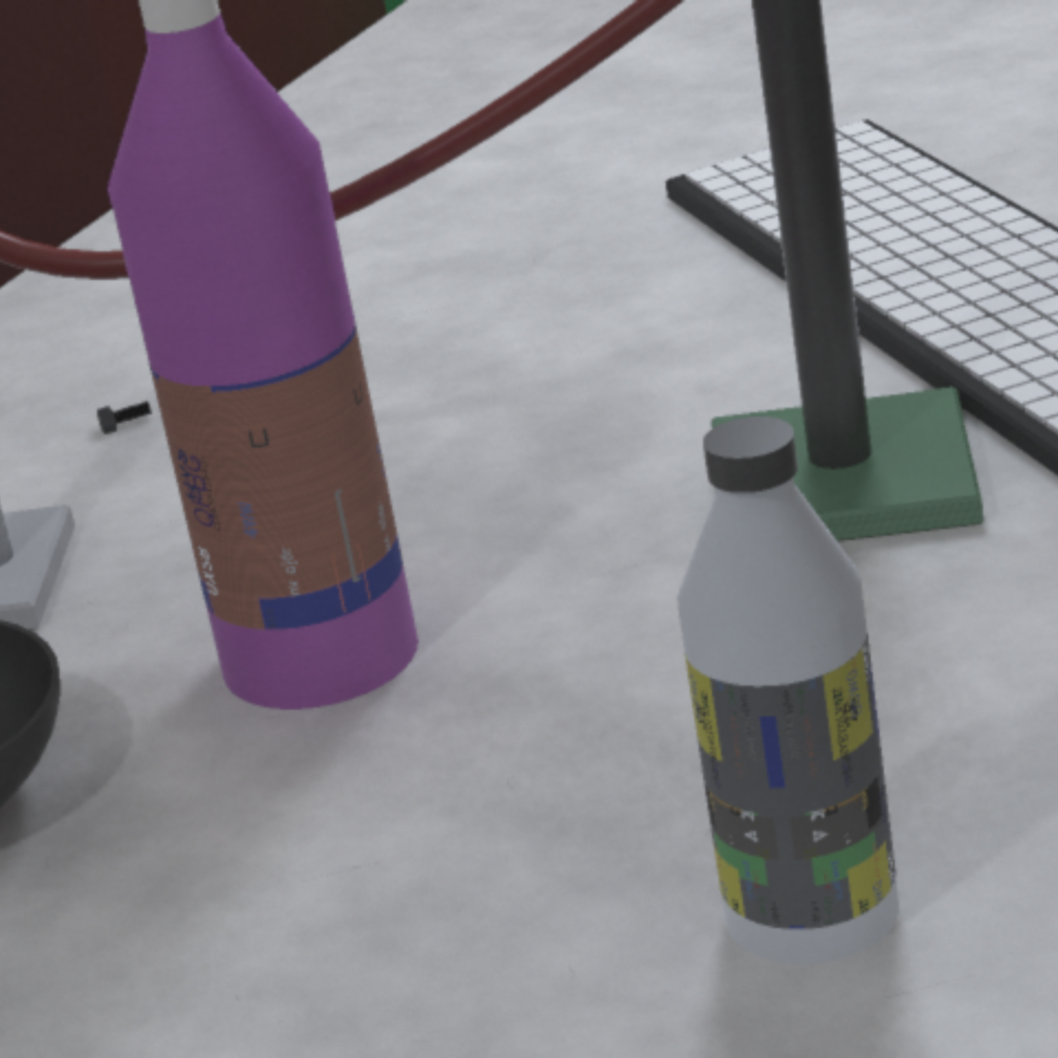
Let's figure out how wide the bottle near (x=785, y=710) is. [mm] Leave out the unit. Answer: 60
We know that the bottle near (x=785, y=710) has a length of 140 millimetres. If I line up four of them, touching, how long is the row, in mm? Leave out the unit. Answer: 560
